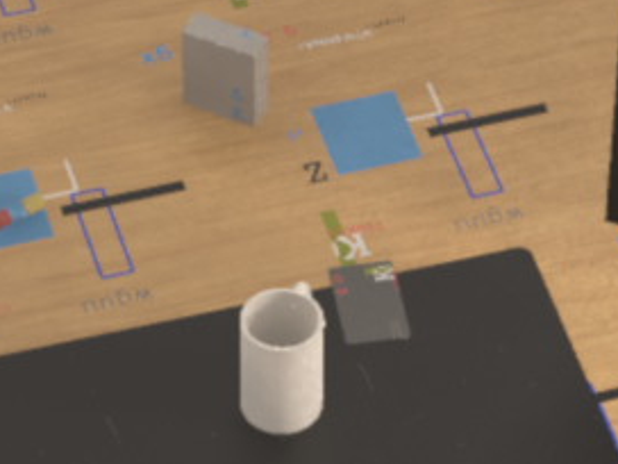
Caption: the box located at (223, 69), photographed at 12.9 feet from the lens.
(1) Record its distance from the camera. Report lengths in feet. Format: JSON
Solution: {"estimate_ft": 12.9}
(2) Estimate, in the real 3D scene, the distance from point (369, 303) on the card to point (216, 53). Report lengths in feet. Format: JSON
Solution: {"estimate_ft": 0.9}
